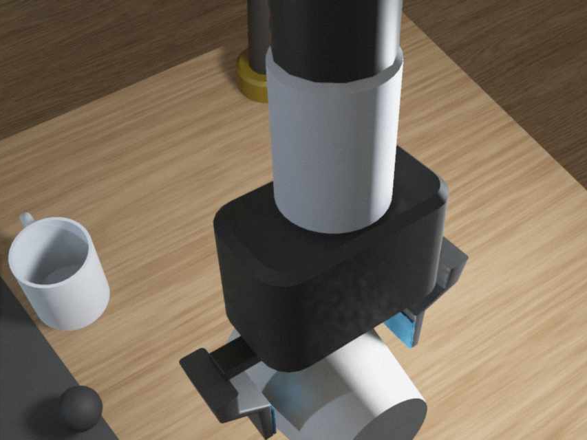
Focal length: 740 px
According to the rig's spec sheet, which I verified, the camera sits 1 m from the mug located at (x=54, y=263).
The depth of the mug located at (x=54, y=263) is 1 m.
